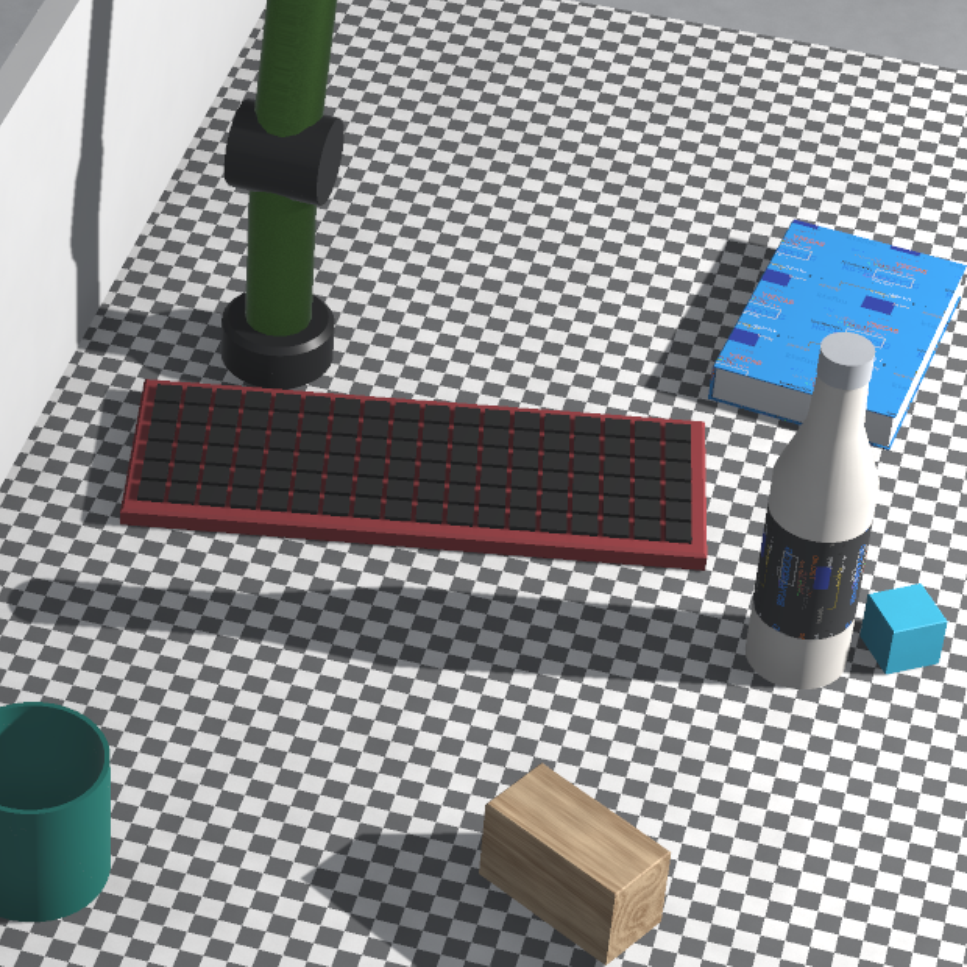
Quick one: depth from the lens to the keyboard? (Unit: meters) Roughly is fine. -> 2.1
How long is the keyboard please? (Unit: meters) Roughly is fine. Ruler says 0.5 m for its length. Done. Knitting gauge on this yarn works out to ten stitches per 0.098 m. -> 0.5
